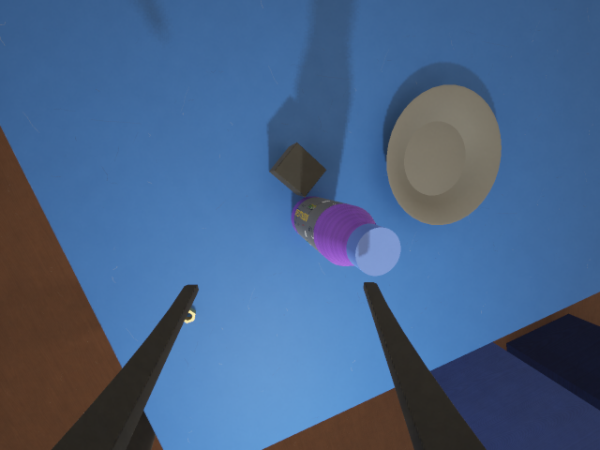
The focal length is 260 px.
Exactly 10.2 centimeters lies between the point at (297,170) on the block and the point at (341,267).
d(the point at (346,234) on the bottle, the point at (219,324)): 14.8 centimeters.
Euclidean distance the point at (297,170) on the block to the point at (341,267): 10.2 centimeters.
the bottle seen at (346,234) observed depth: 12.8 centimeters.
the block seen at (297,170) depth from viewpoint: 18.1 centimeters.
